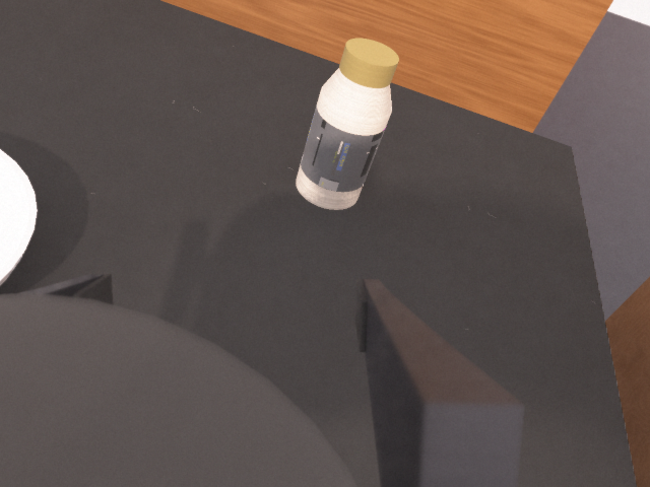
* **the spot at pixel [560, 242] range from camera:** 38.3 centimeters
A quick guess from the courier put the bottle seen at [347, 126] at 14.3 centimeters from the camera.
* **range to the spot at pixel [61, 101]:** 35.3 centimeters
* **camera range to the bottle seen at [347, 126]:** 30.4 centimeters
